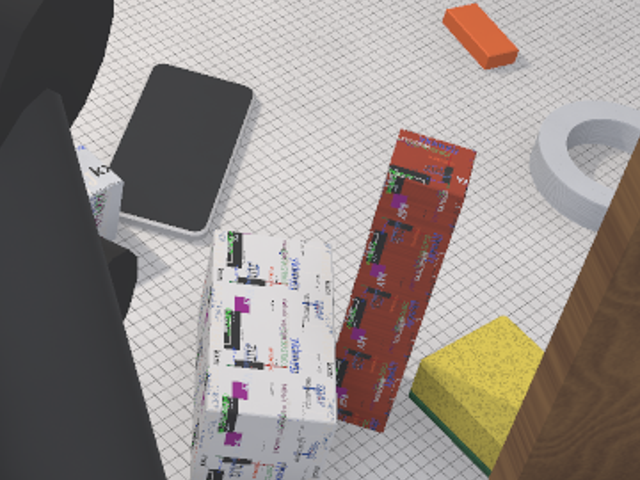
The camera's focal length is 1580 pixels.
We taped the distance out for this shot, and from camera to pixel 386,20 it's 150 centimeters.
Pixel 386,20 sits 150 centimeters from the camera.
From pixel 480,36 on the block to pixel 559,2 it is 14 centimeters.
